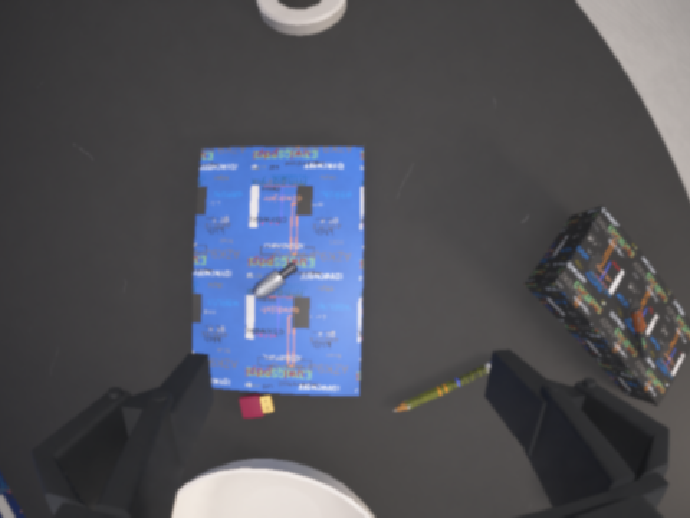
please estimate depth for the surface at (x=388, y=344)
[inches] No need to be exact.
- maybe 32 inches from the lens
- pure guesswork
13 inches
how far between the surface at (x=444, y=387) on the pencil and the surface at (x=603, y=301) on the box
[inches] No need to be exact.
6 inches
